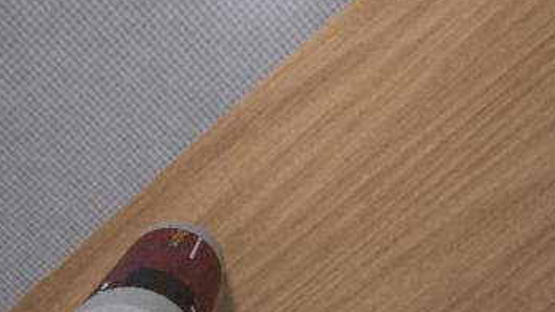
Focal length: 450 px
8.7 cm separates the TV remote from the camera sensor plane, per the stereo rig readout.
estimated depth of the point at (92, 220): 131.5 cm.
